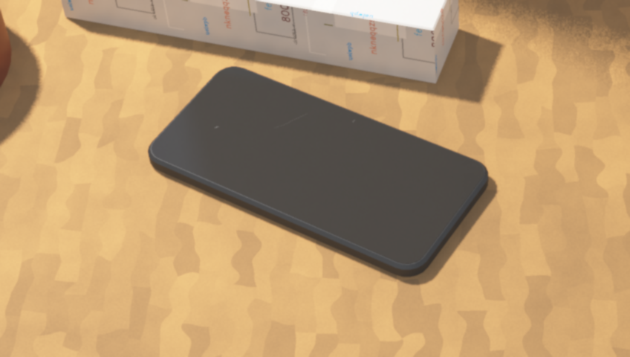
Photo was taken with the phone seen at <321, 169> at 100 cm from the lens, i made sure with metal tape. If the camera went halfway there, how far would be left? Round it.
50 cm
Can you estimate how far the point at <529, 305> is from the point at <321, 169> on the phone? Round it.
16 cm
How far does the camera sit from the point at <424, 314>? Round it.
93 cm
